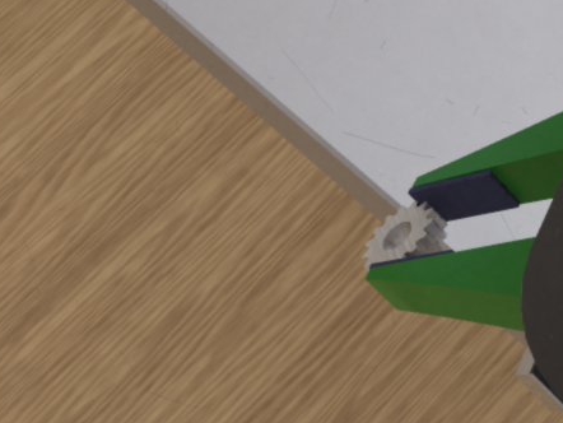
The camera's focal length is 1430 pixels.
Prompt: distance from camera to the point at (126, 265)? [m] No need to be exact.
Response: Approx. 1.34 meters.

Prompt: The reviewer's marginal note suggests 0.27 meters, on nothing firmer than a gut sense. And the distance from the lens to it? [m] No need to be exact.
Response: Approx. 1.34 meters.

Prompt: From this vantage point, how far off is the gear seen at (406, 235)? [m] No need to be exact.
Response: Approx. 0.47 meters.

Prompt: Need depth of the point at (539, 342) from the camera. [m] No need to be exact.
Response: Approx. 0.35 meters.

